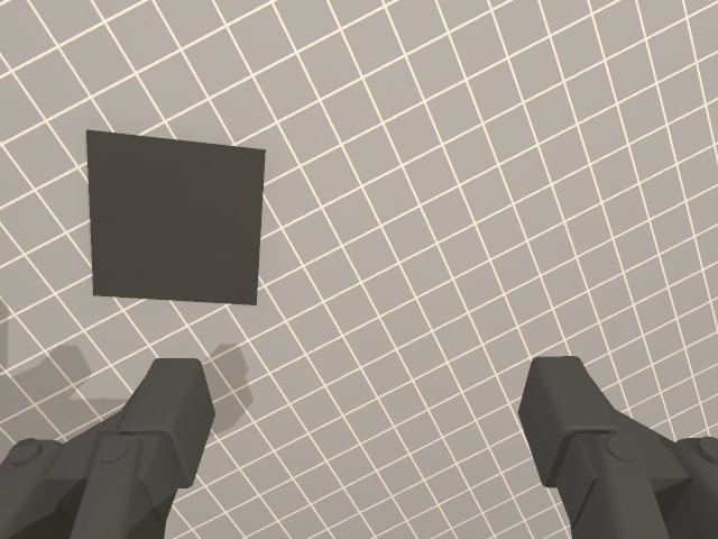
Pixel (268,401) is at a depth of 283 millimeters.
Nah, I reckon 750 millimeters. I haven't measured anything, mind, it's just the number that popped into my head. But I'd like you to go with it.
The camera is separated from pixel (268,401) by 283 millimeters.
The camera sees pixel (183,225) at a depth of 244 millimeters.
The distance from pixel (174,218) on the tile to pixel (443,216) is 146 millimeters.
